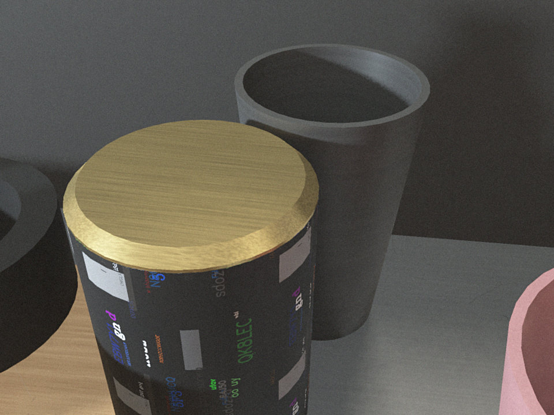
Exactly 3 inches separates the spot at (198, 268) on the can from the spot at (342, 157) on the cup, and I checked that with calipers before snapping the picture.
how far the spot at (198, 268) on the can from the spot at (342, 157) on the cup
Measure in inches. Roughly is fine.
3 inches

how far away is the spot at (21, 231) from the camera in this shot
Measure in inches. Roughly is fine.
~10 inches

